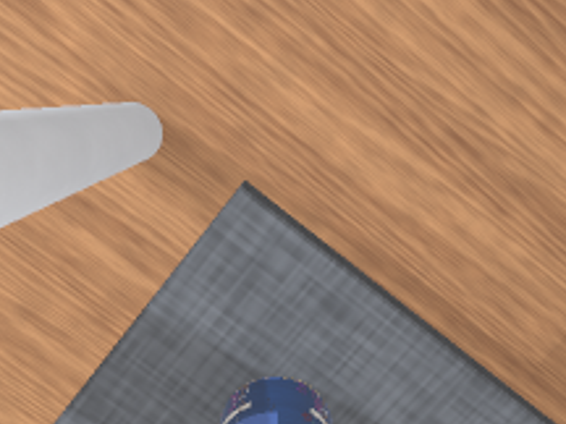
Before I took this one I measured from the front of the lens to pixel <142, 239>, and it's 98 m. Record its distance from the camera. That 98 m doesn't fit this picture. I'd estimate 97.7 cm.
